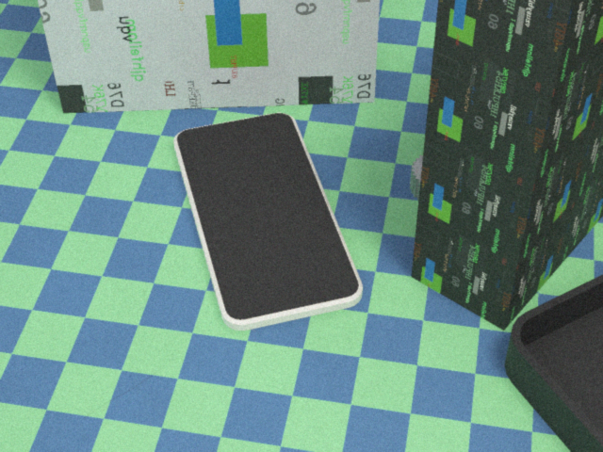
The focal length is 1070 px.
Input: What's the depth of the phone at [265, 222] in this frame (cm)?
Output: 60.6
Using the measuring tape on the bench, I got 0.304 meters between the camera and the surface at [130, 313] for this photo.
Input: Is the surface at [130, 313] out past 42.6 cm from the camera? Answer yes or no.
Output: no
